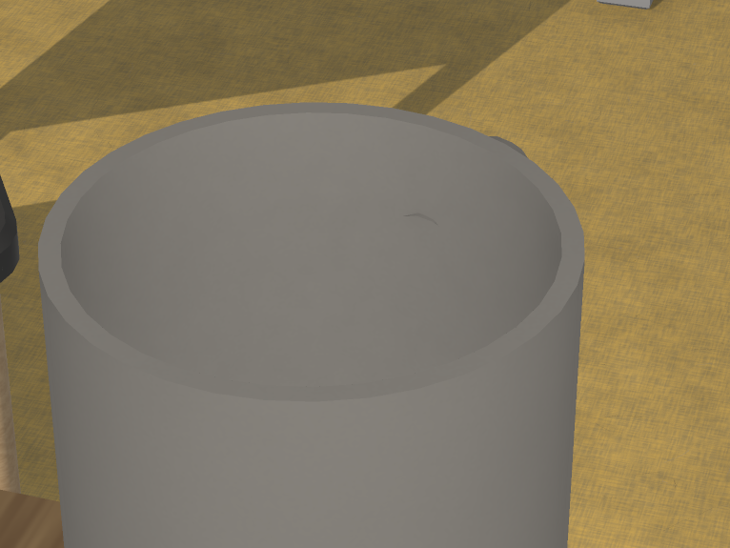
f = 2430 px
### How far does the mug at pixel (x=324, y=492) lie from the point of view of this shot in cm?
29.9 centimeters or so.

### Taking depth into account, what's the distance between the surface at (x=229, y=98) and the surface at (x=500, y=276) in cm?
Close to 205 centimeters.

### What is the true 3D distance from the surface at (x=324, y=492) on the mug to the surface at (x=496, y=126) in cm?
~205.2 centimeters

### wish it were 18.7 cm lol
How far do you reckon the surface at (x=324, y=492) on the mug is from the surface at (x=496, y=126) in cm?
approx 205.2 centimeters

